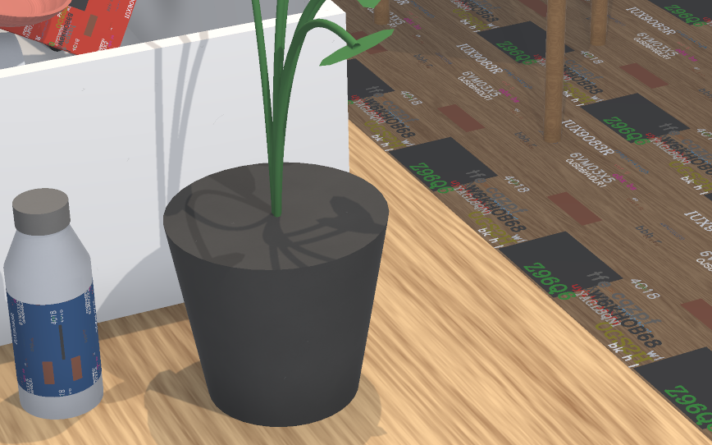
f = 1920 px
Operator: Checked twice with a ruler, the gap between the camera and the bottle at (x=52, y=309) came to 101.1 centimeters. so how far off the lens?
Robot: 101.1 centimeters
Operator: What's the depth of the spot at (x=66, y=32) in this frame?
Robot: 135.5 centimeters
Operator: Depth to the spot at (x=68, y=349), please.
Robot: 102.5 centimeters
